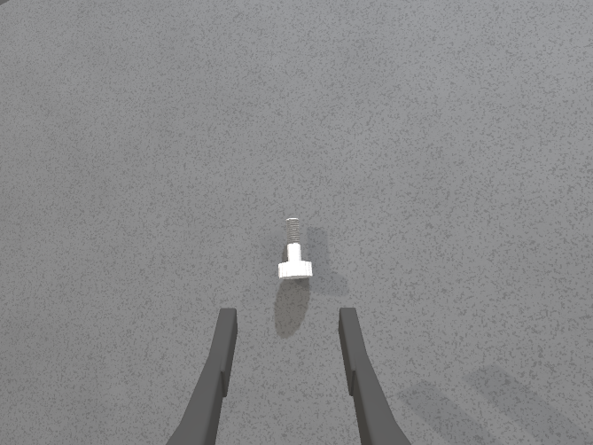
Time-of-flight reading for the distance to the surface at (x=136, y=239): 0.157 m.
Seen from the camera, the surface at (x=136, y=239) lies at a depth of 0.157 m.
